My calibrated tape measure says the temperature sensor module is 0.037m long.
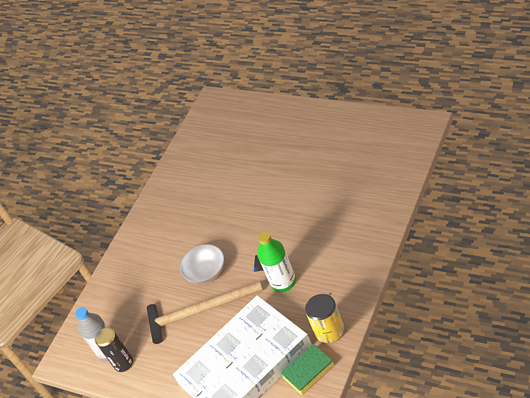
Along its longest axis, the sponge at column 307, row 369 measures 0.11m.
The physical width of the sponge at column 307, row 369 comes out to 0.07m.
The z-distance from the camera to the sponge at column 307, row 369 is 2.26m.
